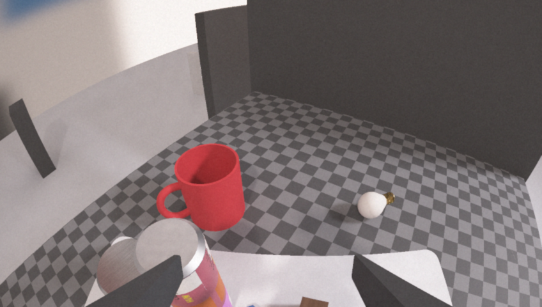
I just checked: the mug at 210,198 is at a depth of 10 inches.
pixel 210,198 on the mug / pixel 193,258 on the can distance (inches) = 5
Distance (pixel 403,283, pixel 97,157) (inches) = 85
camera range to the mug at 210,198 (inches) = 10
